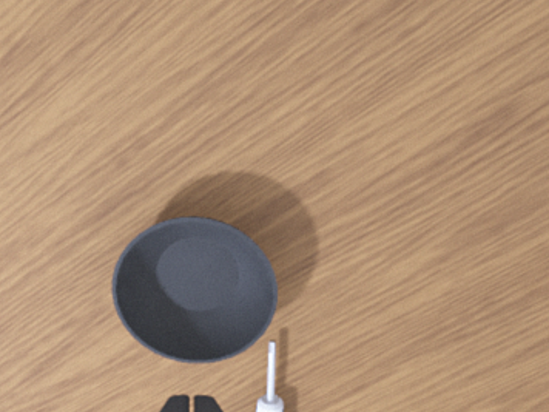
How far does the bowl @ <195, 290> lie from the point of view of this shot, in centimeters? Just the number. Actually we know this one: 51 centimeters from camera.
51
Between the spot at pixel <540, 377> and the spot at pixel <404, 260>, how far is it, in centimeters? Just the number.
18.2
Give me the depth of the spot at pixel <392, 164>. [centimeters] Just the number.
48.3
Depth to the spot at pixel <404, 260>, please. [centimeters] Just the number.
51.3
